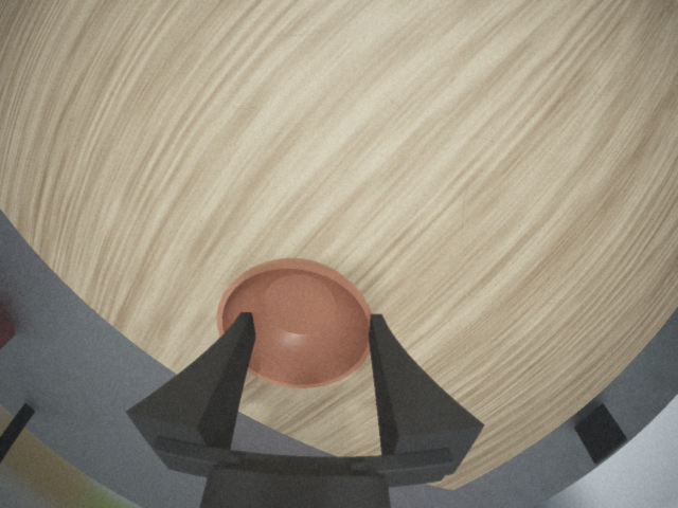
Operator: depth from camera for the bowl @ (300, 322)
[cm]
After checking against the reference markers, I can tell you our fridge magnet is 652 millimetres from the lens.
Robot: The depth is 17.4 centimeters.
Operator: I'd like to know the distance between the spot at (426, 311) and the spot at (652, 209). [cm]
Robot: 21 centimeters
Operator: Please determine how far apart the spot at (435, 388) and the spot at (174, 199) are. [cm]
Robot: Estimated: 15.3 centimeters.
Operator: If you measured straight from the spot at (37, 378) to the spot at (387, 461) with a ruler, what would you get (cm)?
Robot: Somewhere around 255.7 centimeters.
